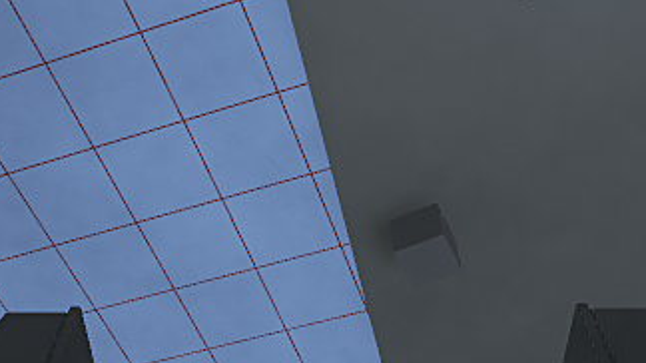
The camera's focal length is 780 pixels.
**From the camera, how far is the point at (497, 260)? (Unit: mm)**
415

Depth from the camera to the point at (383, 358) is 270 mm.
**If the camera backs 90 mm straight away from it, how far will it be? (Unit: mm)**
360

